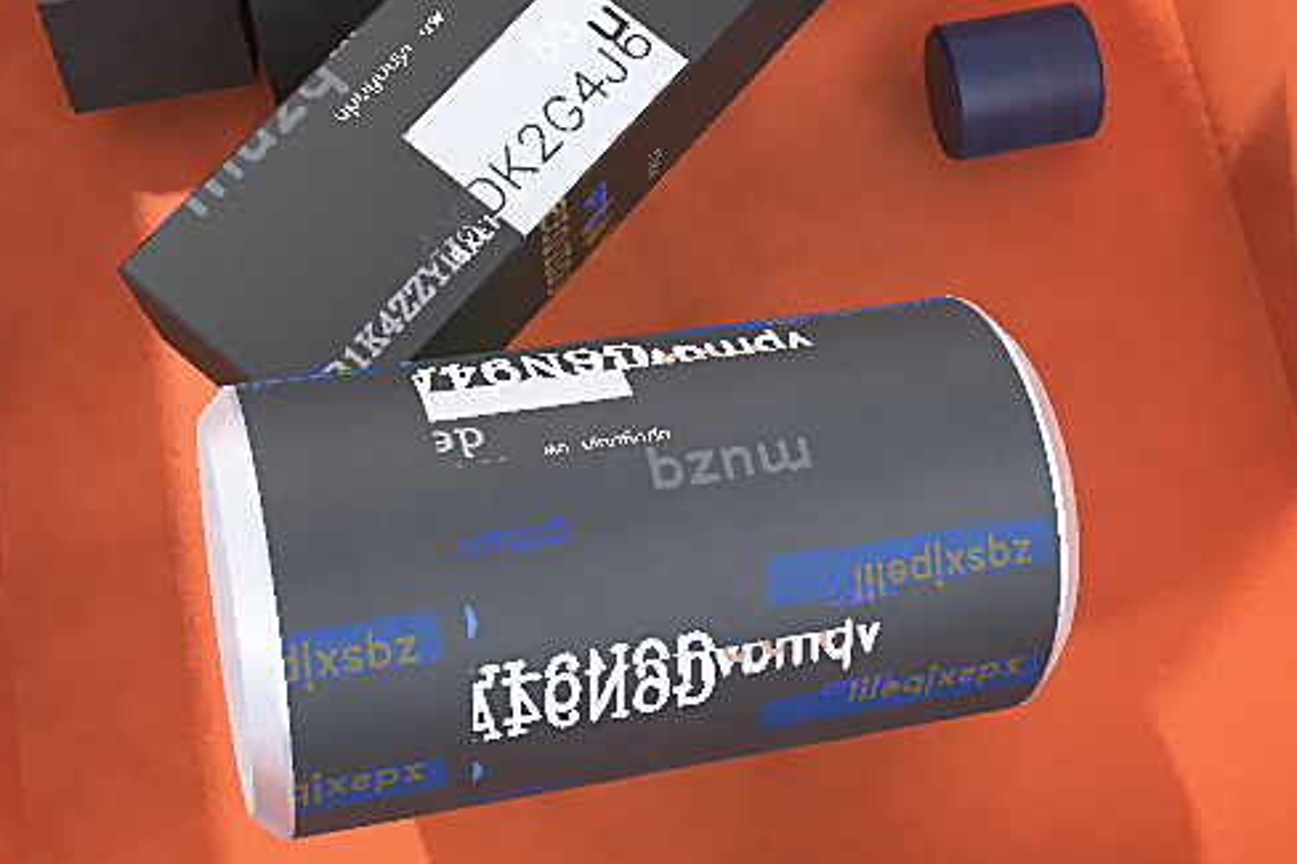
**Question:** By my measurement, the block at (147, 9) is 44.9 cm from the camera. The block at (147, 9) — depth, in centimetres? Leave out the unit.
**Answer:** 44.9

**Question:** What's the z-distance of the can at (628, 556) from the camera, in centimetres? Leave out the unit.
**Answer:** 28.9

